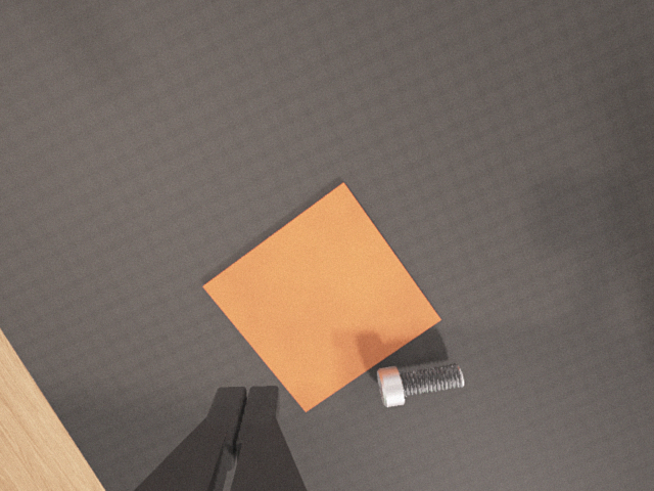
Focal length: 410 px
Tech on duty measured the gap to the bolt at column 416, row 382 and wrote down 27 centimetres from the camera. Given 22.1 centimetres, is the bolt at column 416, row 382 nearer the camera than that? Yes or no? no
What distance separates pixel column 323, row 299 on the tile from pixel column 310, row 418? around 8.9 centimetres
